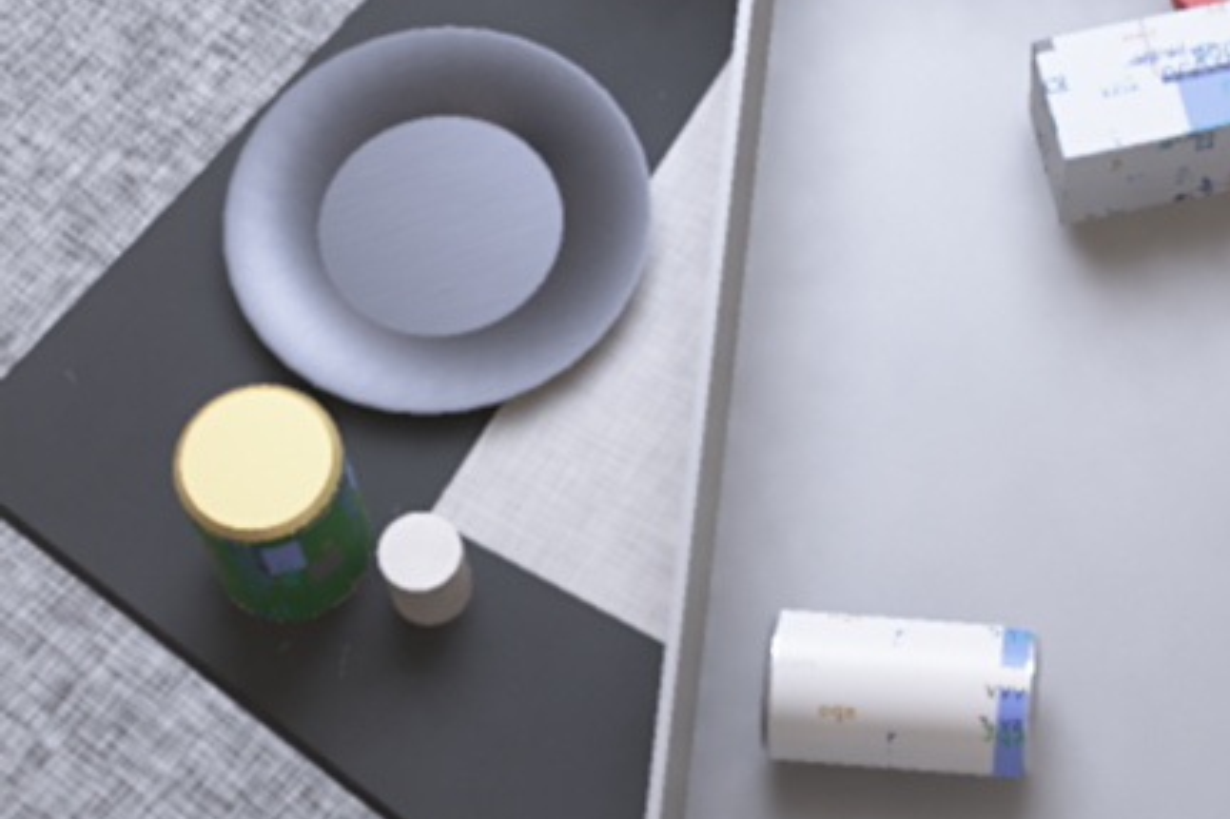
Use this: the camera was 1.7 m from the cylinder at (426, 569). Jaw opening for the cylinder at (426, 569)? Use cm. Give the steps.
Distance from the camera = 170.0 cm (as stated)
Edge pixels: (386, 581), (462, 556)
Span in pixels = sqrt((462 - 386)^2 + (581 - 556)^2) = 80 px
Focal length: about 3850 px
True span = distance from the camera * span in pixels / focal length = 170.0 * 80 / 3850 = 3.5 cm
